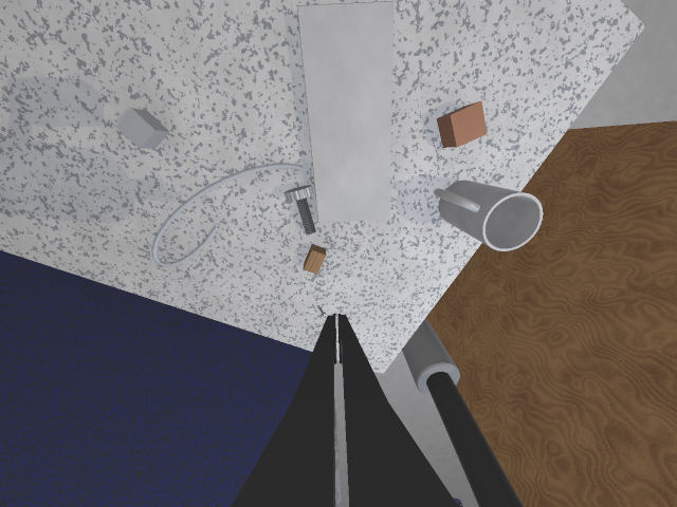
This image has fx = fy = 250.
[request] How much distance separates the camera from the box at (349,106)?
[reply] about 28.9 cm
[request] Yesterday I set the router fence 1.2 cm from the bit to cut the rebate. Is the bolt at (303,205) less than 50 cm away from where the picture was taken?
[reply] yes
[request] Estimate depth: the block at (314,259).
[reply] about 36 cm
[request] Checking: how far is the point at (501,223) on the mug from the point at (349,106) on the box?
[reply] about 24.3 cm
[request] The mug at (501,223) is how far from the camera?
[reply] about 32 cm
